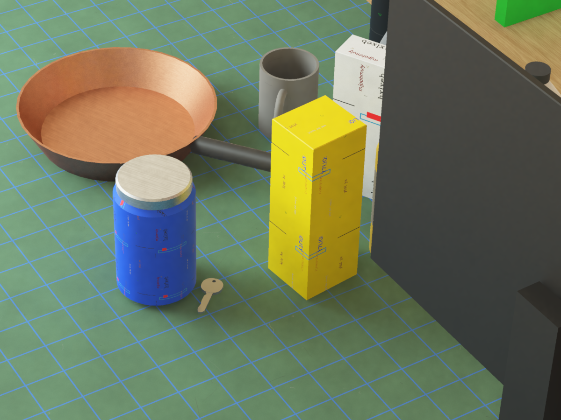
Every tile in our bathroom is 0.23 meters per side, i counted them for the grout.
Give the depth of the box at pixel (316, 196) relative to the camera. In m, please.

1.86 meters.

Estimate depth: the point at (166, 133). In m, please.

2.17 meters.

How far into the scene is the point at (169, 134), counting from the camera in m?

2.17 meters.

